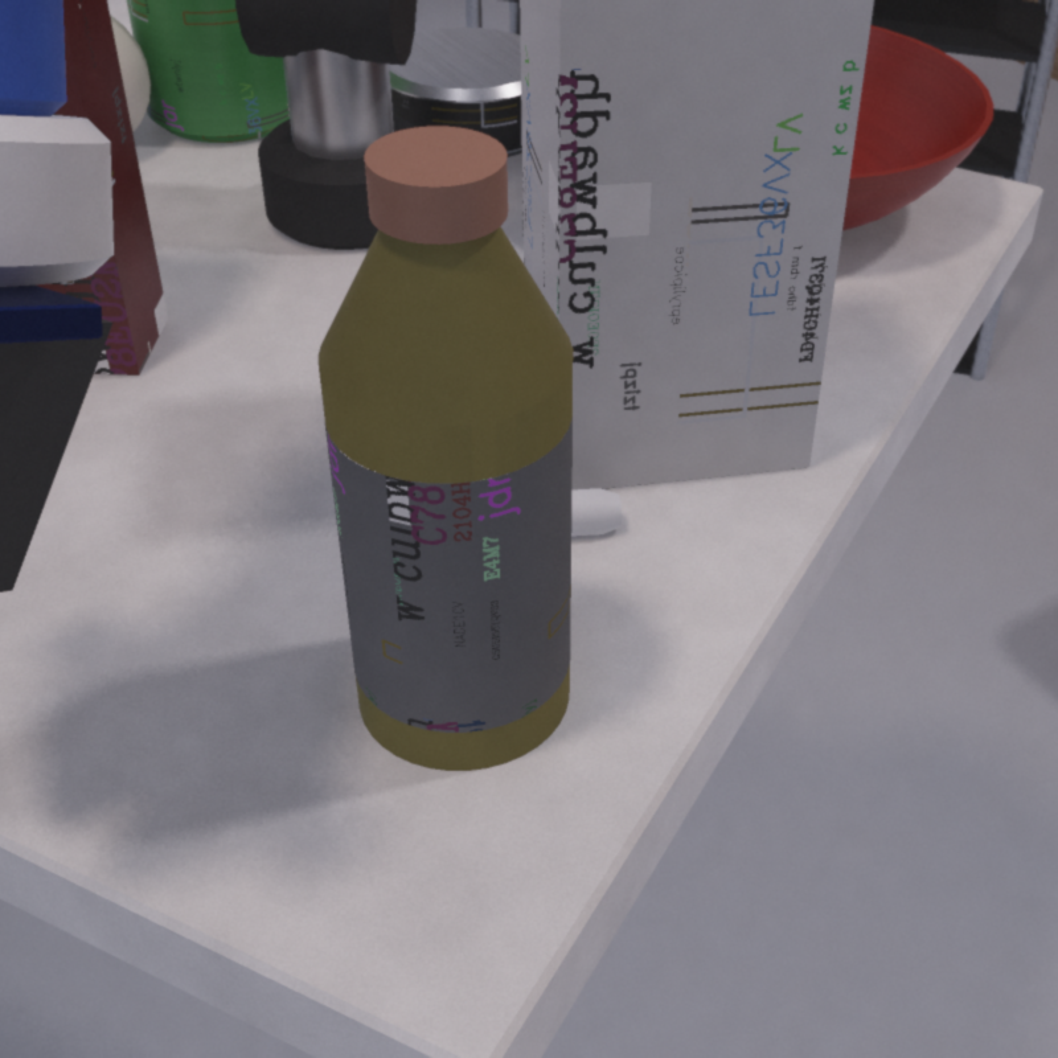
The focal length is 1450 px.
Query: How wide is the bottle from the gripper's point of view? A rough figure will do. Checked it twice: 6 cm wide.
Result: 6 cm
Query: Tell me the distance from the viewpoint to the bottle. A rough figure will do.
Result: 34 cm
